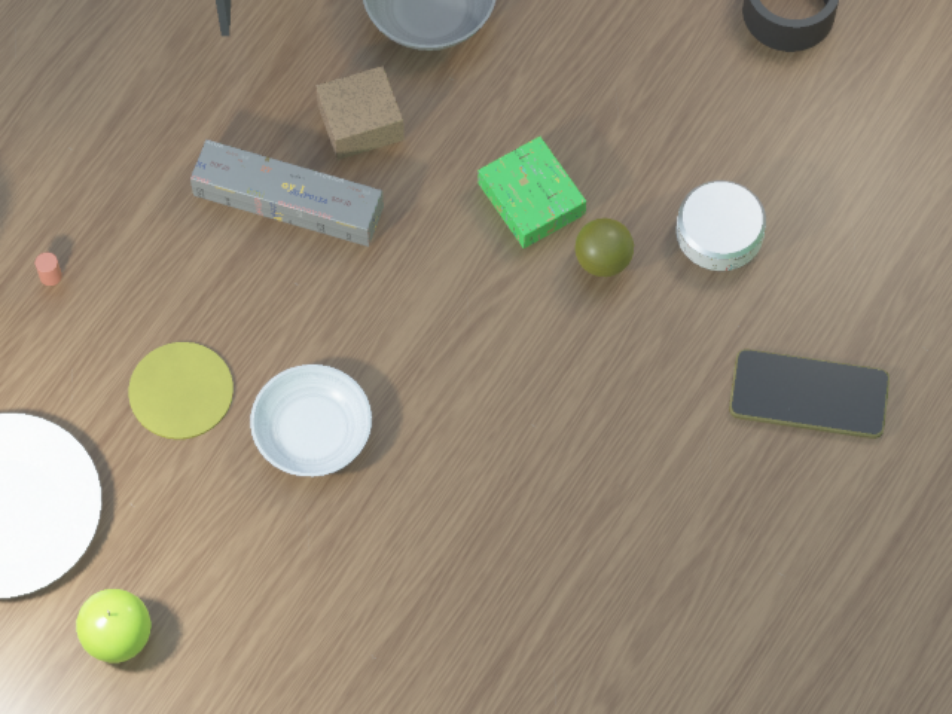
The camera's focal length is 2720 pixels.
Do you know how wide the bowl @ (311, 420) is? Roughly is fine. 0.1 m
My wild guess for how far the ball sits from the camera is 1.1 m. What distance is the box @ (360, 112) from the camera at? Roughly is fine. 2.7 m
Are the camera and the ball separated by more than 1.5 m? yes
